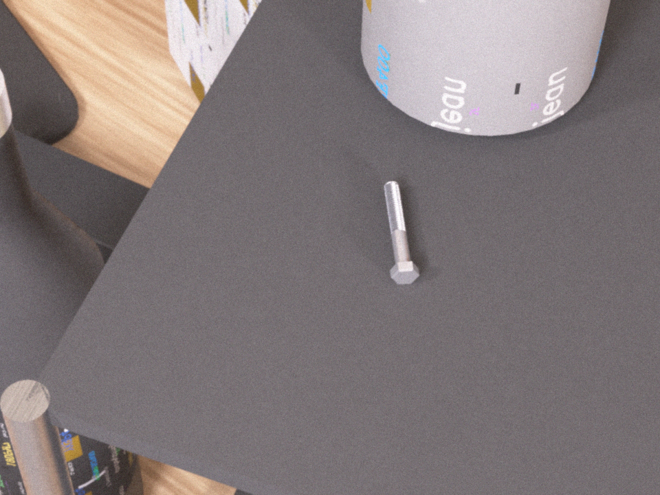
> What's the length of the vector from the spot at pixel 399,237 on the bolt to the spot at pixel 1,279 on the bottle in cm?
17.4
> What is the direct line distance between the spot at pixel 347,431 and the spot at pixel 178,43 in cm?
52.1
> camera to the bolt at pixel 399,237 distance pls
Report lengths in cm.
47.3
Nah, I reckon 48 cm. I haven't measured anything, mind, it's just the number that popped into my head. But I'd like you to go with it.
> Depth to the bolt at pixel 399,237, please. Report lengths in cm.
47.3
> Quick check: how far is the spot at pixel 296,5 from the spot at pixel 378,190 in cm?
9.2
